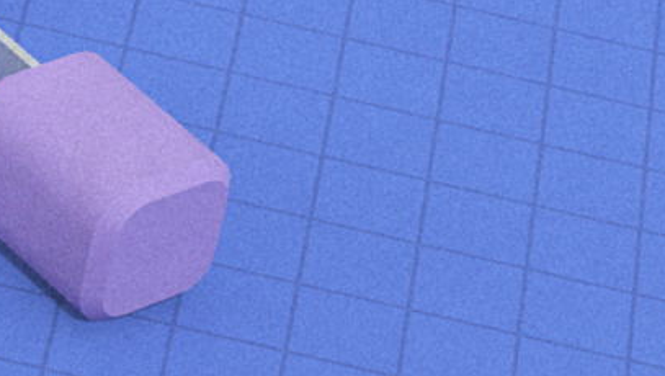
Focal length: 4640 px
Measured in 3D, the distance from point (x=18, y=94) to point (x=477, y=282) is 0.07 metres.
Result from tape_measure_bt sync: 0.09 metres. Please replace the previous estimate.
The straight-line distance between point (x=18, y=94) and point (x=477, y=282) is 0.09 metres.
